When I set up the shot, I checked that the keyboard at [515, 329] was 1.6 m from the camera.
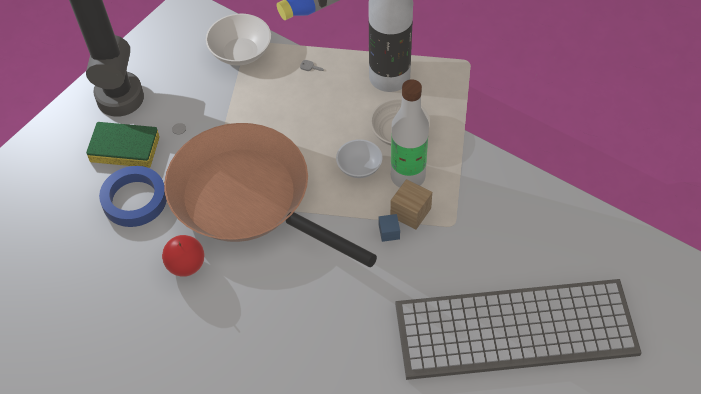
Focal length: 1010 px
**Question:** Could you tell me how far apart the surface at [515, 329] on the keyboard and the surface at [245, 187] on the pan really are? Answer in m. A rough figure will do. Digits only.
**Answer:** 0.5

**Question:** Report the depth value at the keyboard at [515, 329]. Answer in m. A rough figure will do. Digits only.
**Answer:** 1.6

